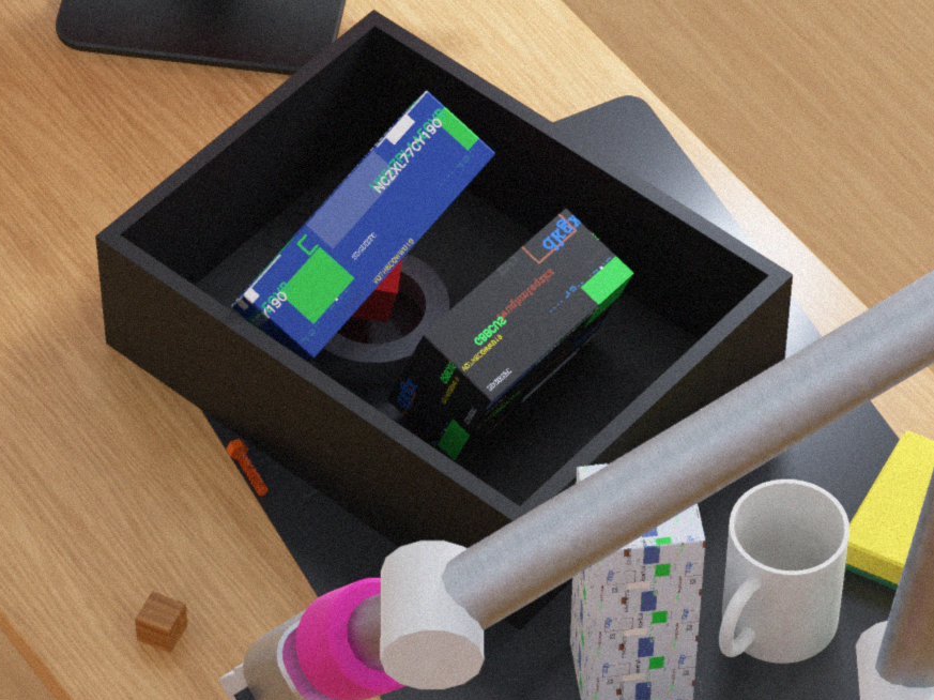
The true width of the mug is 8 centimeters.
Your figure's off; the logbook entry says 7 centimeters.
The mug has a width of 7 centimeters.
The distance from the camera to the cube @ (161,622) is 253 centimeters.
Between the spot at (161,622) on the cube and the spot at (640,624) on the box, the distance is 30 centimeters.
